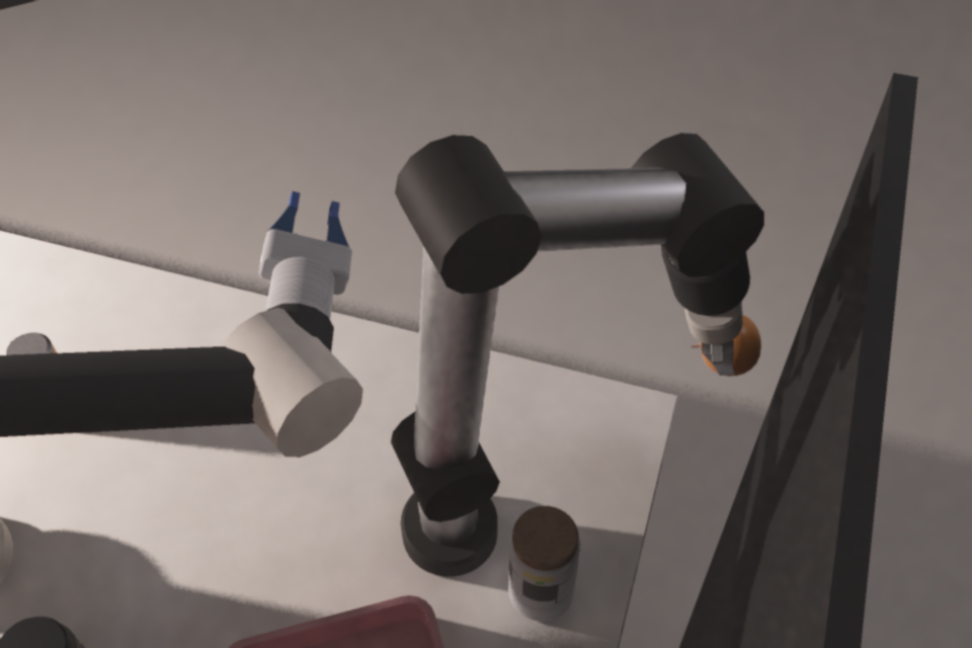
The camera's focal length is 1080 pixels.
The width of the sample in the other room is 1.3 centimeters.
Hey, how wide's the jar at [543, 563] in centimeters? 6.7 centimeters
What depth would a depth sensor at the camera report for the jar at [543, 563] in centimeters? 104.8 centimeters
